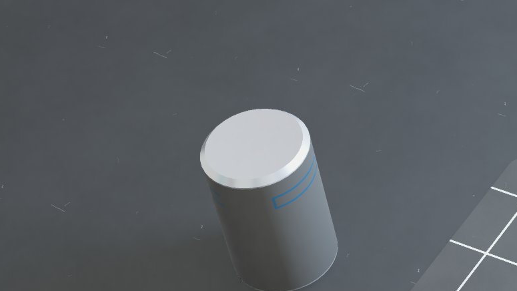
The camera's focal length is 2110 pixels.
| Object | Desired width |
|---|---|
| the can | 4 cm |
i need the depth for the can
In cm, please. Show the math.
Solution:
Physical span ≈ 7.2 cm
Edge pixels: (217, 214), (322, 186)
Span in the image = √((322 − 217)² + (214 − 186)²) = 109 px
Depth = focal length × physical span / span in the image = 2110 × 7.2 / 109 = 139.4 cm
